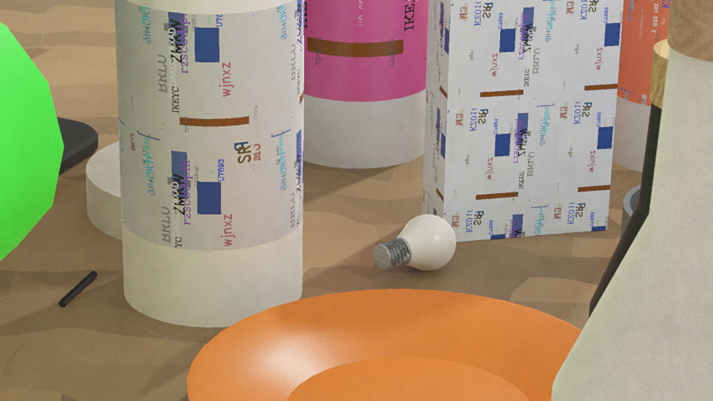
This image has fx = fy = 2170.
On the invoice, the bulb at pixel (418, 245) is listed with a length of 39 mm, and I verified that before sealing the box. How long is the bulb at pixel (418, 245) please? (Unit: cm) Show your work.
Physical size ≈ 3.9 cm, as given
Answer: 3.9 cm
